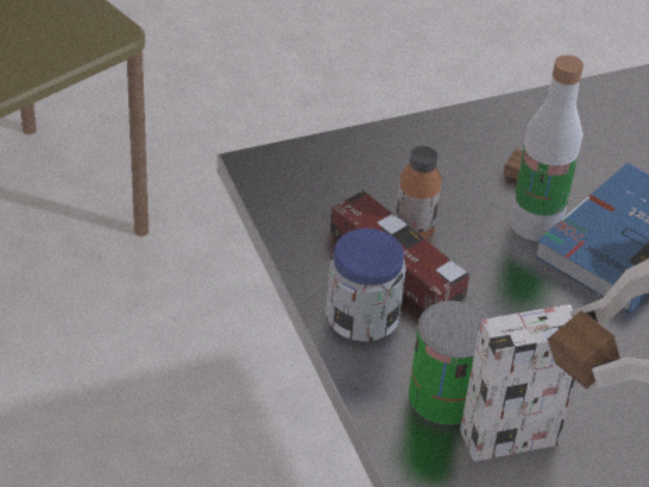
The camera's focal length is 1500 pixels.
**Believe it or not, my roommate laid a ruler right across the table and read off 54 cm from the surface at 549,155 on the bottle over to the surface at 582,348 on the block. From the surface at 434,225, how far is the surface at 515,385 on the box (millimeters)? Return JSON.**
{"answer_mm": 330}

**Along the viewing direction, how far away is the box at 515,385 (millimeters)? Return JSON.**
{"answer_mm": 1406}

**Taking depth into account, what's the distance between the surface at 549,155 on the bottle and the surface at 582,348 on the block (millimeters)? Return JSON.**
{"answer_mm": 540}

